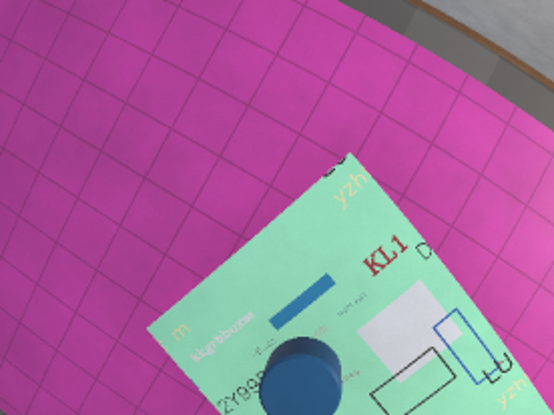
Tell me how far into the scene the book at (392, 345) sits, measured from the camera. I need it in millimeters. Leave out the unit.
231
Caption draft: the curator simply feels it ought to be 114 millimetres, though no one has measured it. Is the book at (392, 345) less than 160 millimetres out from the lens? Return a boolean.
False
